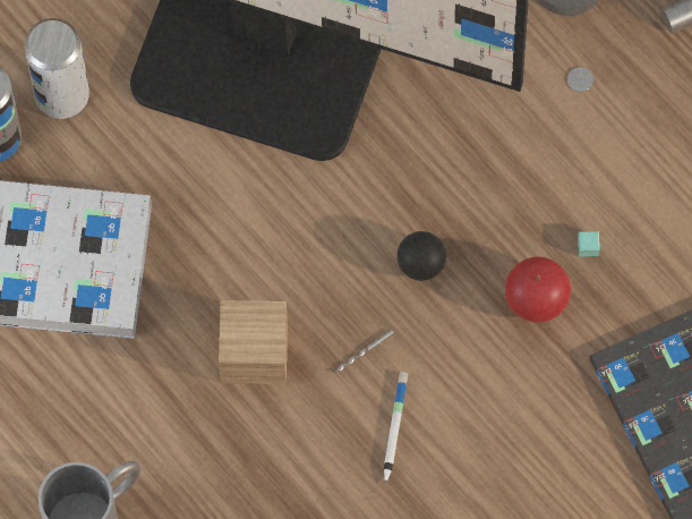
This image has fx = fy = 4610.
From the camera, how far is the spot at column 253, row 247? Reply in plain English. The z-distance from the camera to the spot at column 253, row 247 is 4.41 metres.
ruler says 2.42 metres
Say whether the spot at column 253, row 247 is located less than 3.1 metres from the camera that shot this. yes
